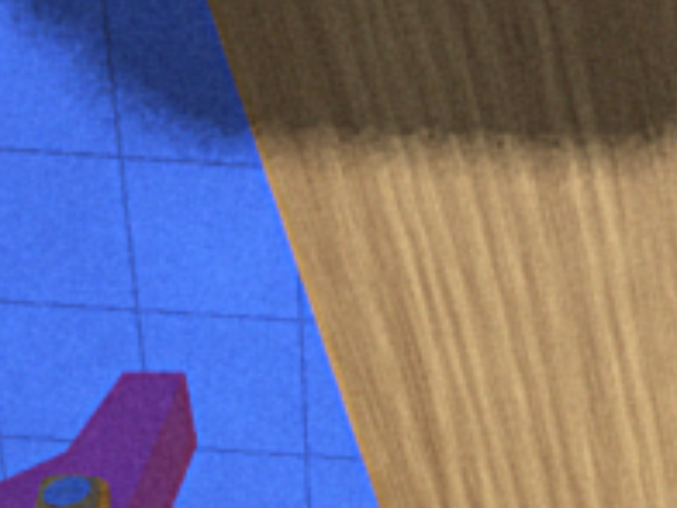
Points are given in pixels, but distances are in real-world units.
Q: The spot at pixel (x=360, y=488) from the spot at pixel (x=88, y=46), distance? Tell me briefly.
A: About 11.4cm.
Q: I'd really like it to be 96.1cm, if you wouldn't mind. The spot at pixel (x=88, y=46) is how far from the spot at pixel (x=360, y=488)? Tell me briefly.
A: Looks like 11.4cm.
